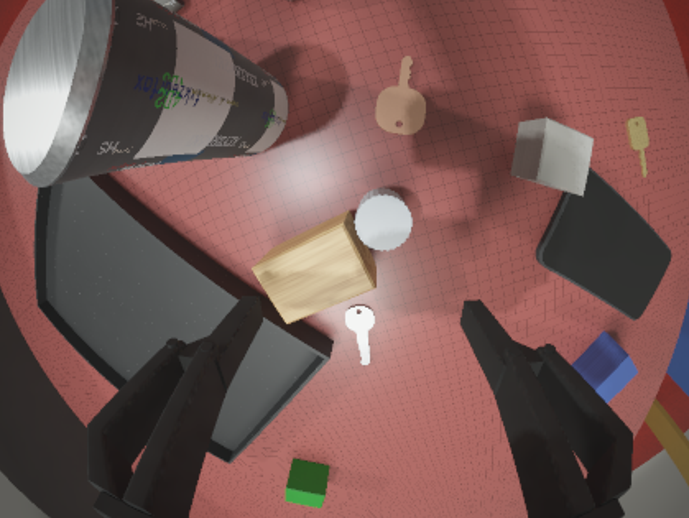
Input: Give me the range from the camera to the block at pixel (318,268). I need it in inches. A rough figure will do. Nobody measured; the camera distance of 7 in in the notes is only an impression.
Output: 6
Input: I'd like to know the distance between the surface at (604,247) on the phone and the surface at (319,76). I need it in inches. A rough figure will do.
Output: 9
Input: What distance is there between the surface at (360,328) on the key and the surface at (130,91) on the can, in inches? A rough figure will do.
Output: 7
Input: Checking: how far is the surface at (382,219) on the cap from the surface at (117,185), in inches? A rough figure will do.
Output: 8
